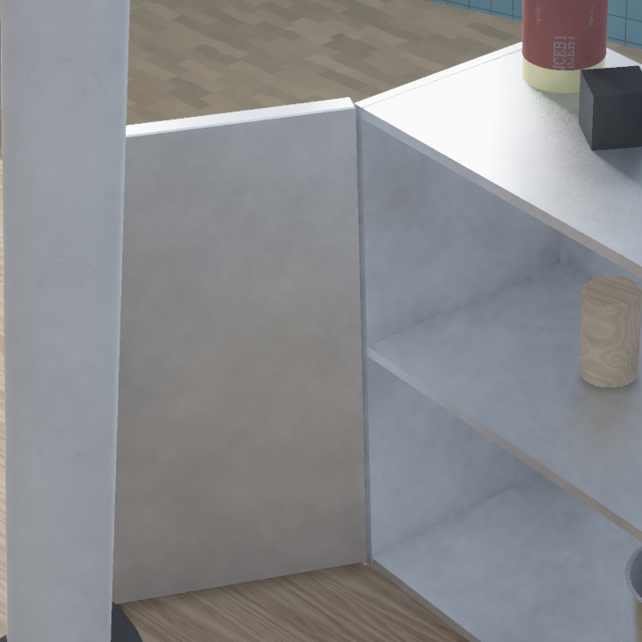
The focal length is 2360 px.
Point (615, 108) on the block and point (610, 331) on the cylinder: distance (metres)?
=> approx. 0.15 m
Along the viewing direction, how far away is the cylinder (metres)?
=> approx. 1.42 m
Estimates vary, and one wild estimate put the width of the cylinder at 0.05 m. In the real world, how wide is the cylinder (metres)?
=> approx. 0.04 m
